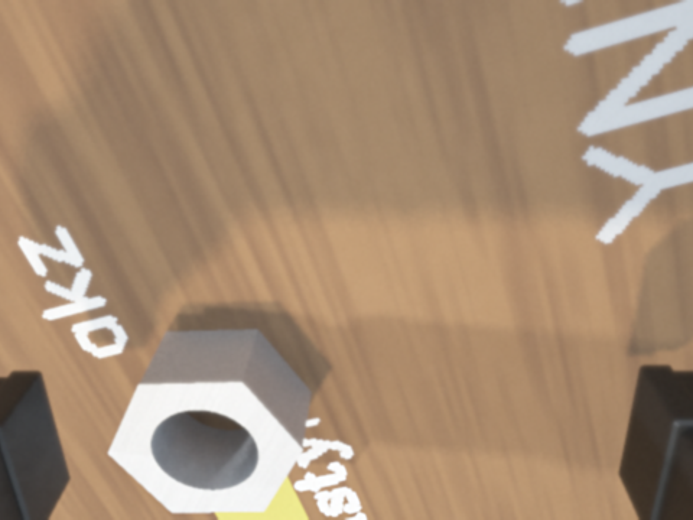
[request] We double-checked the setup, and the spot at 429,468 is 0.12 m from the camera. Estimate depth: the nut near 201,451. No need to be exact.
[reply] ~0.11 m
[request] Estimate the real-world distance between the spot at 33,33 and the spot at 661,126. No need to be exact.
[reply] ~0.08 m
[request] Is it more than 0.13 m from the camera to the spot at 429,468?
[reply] No
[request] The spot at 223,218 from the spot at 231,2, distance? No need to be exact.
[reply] ~0.03 m
